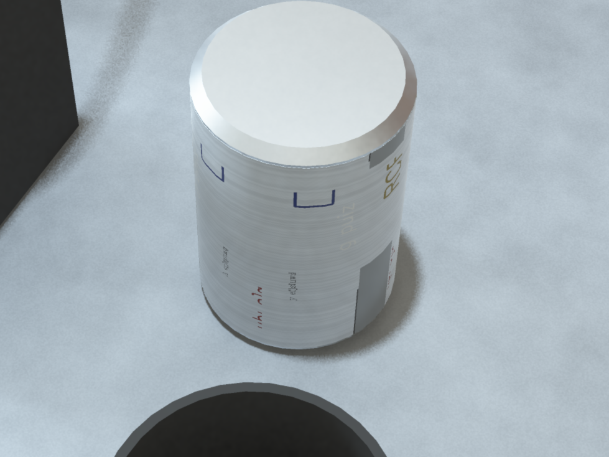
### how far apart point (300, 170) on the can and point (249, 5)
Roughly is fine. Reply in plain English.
About 8 inches apart.

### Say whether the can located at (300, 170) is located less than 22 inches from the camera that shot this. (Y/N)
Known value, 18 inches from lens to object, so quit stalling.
Y.

